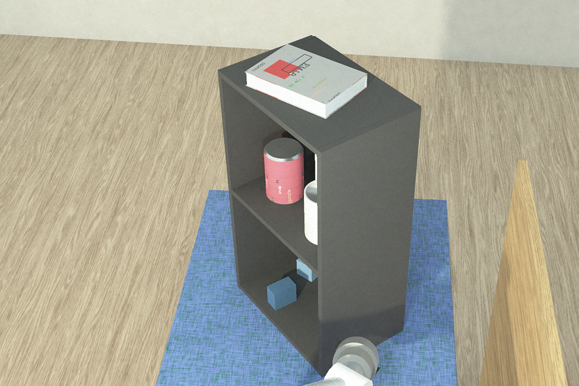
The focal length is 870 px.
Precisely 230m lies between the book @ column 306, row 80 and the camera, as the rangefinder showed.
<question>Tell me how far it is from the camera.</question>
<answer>I think there's been a mix-up: it looks like 1.46m, not 230m.</answer>
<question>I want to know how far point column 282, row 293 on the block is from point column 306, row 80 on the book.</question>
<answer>About 0.52m apart.</answer>
